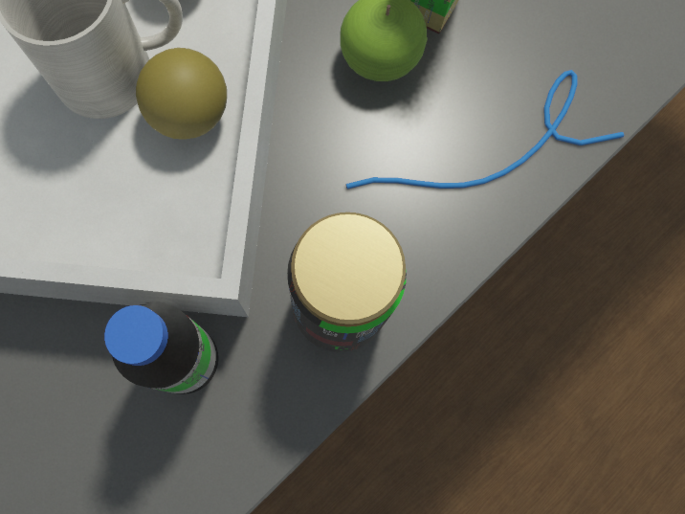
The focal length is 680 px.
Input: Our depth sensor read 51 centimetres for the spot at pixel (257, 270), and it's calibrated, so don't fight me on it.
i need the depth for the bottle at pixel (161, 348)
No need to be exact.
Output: approximately 35 centimetres
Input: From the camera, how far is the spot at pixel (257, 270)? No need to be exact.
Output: 51 centimetres
